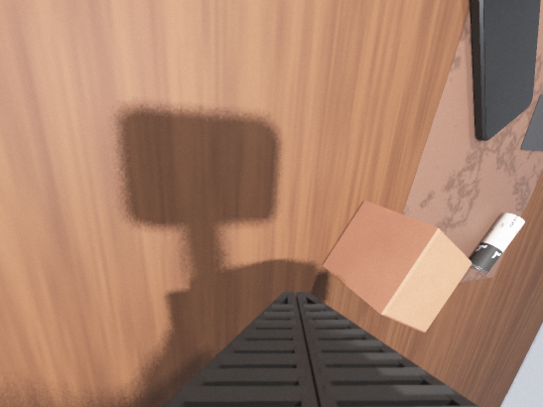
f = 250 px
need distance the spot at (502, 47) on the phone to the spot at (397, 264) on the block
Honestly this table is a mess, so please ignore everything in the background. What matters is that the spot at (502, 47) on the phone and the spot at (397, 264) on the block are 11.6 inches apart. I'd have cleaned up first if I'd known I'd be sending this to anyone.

11.6 inches.

